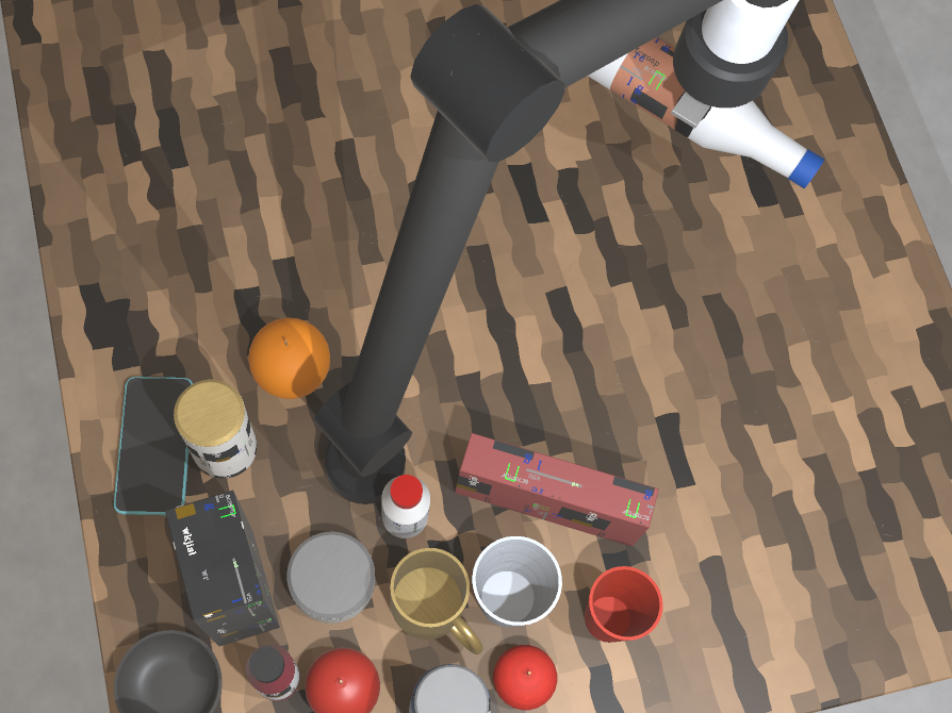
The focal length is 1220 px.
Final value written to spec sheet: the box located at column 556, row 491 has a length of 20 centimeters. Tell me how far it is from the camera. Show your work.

True size: about 20.0 cm, as given
Edge pixels: (462, 462), (650, 519)
Size in pixels = sqrt((650 - 462)^2 + (519 - 462)^2) = 196 px
Depth = focal length * true size / size in pixels = 1220 * 20.0 / 196 = 124.5 cm
